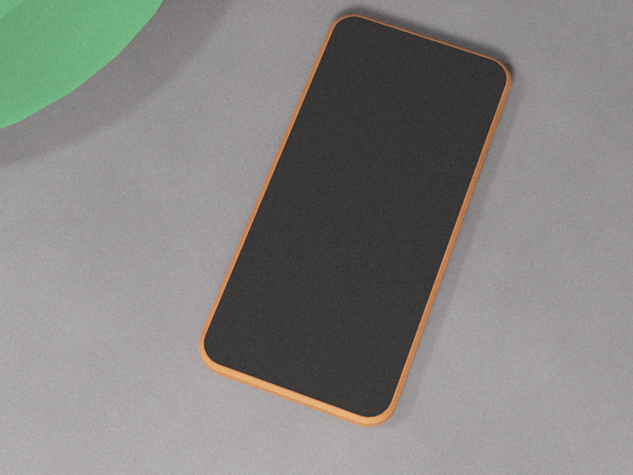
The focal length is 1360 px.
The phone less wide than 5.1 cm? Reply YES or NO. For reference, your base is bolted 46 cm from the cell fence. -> NO
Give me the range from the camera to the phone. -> 51.1 cm
